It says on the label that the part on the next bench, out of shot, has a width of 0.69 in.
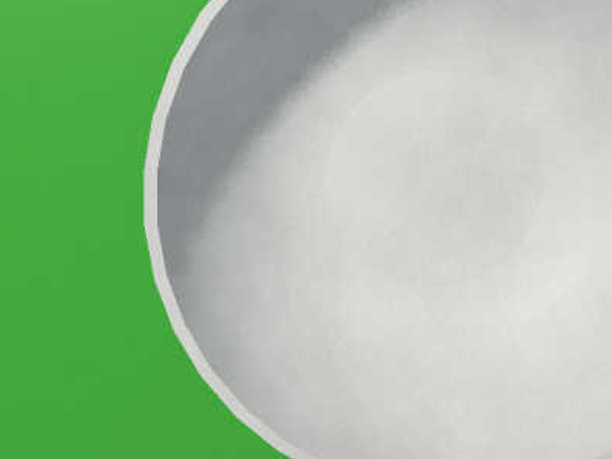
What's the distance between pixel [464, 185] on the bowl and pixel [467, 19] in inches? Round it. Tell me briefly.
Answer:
The segment joining pixel [464, 185] on the bowl and pixel [467, 19] has a length of 2 in.
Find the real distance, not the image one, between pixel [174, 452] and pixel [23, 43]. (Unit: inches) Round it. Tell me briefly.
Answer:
Measured in 3D, the distance from pixel [174, 452] to pixel [23, 43] is 5 in.
